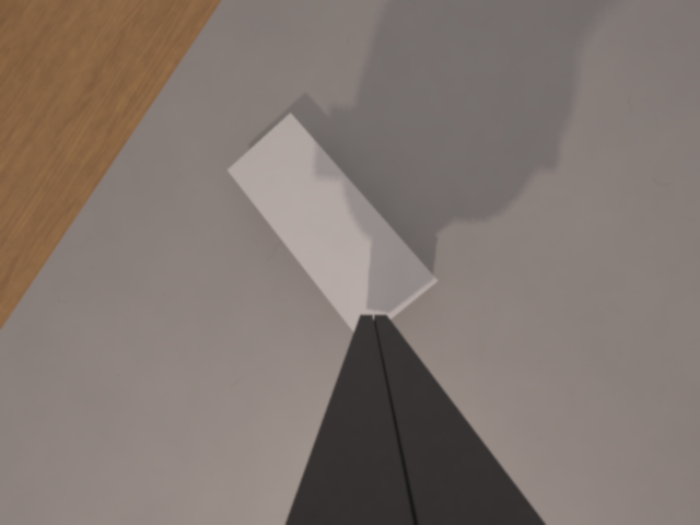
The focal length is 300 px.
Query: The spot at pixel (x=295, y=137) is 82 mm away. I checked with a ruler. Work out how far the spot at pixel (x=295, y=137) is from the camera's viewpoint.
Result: 82 mm.
